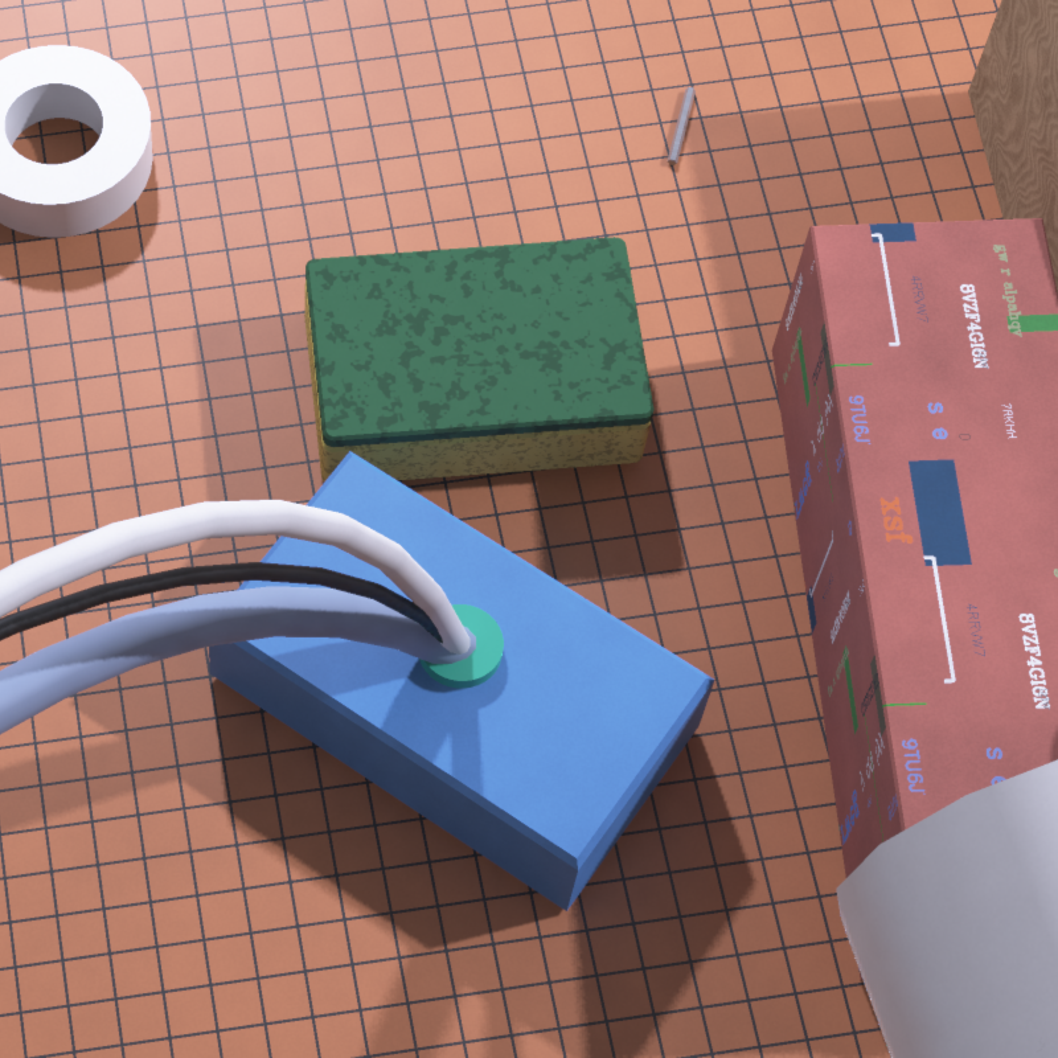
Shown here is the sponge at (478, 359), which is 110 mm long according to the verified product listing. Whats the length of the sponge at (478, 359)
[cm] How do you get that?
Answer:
True size ≈ 11.0 cm (from the question)
No estimate is needed, so the answer is 11.0 cm.
